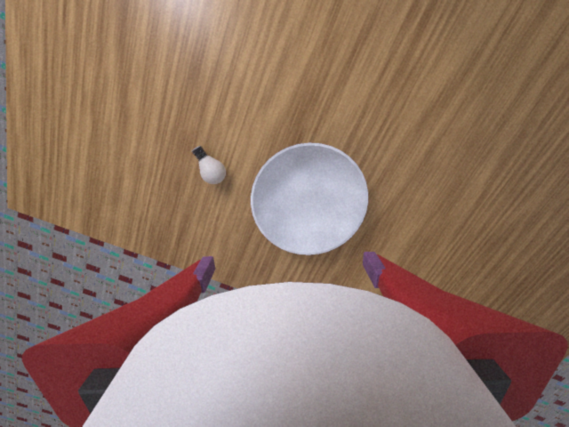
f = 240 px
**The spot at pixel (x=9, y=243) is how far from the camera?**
123.8 centimetres.

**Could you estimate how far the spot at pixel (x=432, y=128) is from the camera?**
32.2 centimetres.

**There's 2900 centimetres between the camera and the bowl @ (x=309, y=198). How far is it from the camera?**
Roughly 35.7 centimetres. The 2900 centimetres figure must have the wrong number or unit.

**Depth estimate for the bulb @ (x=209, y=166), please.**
31.6 centimetres.

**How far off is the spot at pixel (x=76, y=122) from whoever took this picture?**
33.2 centimetres.

